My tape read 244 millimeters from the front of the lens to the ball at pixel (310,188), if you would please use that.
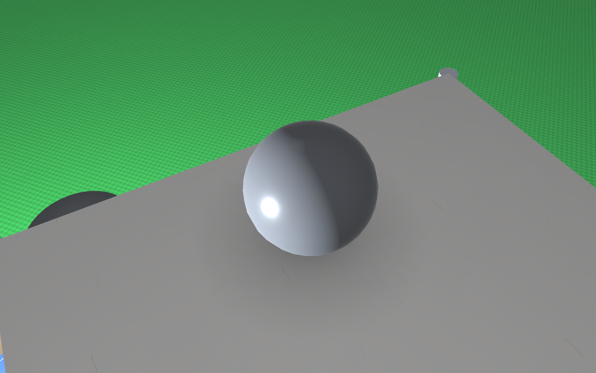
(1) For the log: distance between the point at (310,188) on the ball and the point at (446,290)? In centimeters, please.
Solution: 10.6
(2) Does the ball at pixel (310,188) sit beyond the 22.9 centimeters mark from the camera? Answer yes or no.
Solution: yes
